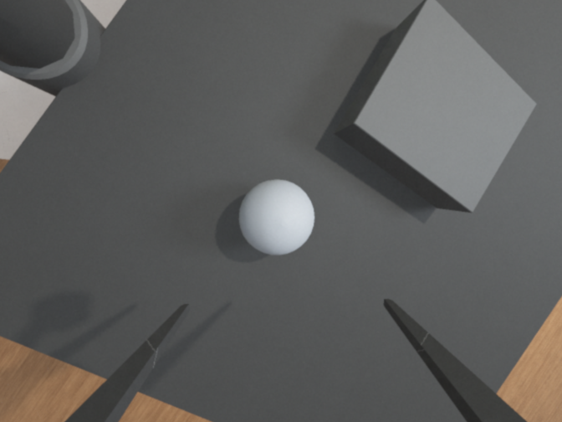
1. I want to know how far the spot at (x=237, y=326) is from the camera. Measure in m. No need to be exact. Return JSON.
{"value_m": 0.26}
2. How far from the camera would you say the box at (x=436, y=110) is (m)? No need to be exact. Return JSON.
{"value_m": 0.22}
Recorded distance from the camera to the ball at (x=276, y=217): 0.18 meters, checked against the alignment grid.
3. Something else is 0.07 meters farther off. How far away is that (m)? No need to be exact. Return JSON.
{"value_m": 0.25}
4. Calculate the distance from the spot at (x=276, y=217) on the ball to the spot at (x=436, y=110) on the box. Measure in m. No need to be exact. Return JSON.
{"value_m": 0.2}
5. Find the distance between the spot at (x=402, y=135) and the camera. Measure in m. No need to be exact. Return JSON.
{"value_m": 0.22}
